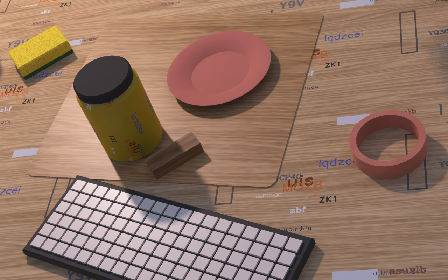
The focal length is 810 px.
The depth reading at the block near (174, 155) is 107 centimetres.
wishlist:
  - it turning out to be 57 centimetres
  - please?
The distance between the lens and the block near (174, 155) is 107 centimetres.
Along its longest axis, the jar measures 15 centimetres.
